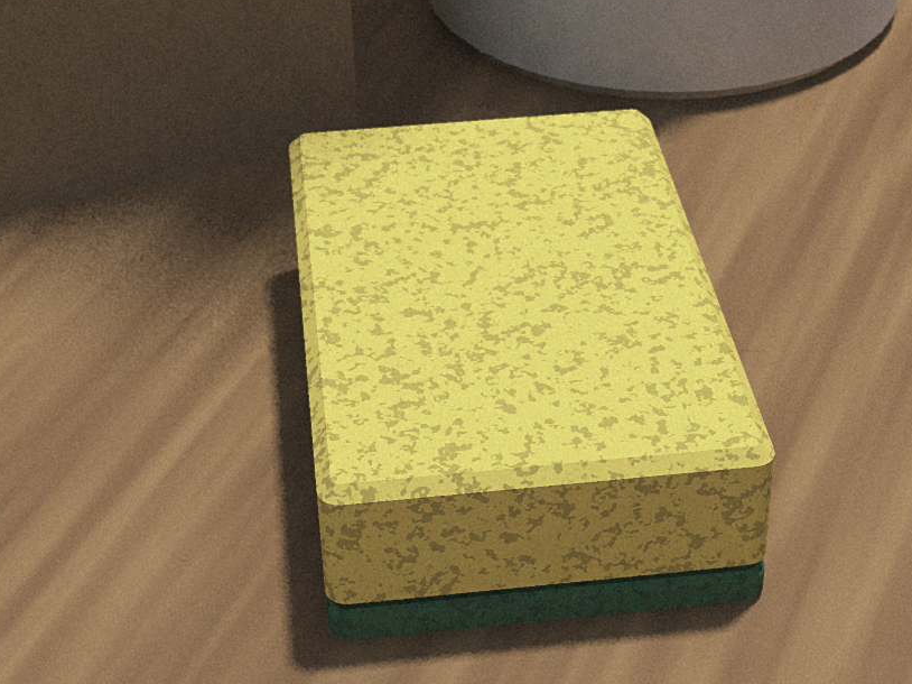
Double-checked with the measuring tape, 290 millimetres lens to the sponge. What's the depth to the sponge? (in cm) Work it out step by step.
Depth: about 29.0 cm (given)
There's nothing to calculate: the depth is 29.0 cm.
